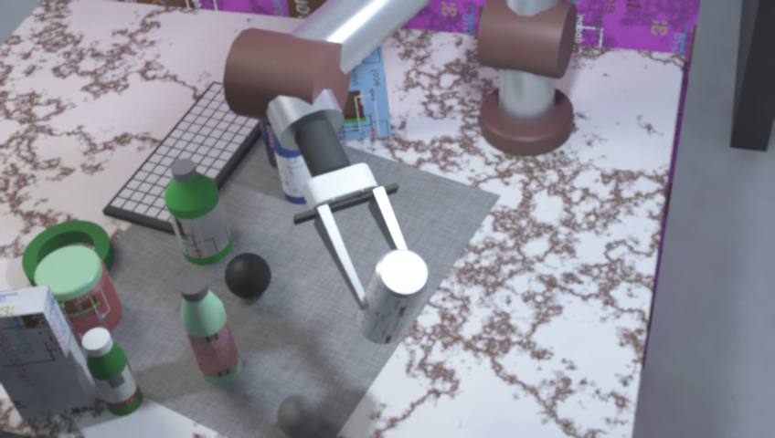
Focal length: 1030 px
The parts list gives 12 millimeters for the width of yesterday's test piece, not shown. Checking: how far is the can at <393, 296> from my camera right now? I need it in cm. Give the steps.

True size ≈ 5.0 cm
Edges: (369, 285), (415, 308)
Apparent size = √((415 - 369)² + (308 - 285)²) = 51 px
Depth = focal length × true size / apparent size = 1030 × 5.0 / 51 = 101.0 cm
